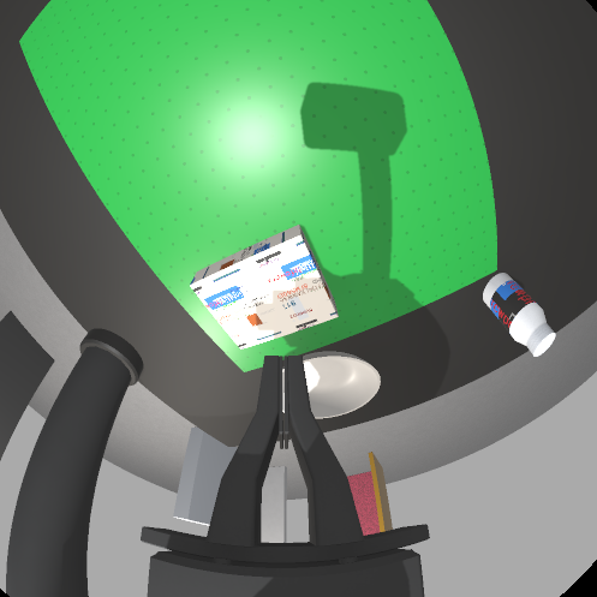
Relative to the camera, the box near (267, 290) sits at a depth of 191 mm.
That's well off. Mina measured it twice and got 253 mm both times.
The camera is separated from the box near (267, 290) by 253 mm.
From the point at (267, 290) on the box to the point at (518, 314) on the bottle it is 307 mm.
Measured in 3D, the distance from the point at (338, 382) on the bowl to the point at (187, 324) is 241 mm.
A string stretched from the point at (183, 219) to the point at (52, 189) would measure 196 mm.
